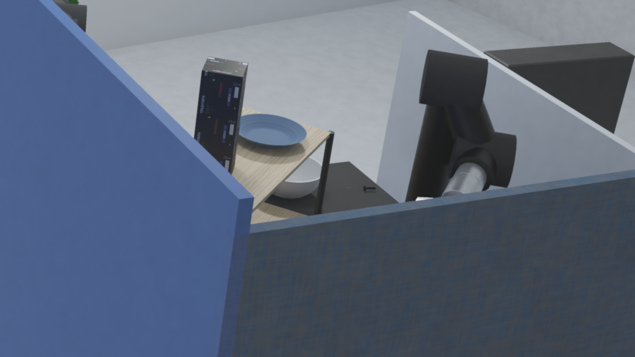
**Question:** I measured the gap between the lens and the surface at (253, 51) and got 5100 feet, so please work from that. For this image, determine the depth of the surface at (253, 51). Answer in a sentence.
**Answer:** Roughly 18.7 feet. The 5100 feet figure must have the wrong number or unit.

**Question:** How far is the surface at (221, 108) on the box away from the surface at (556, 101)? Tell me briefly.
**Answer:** Roughly 2.3 feet in a straight line.

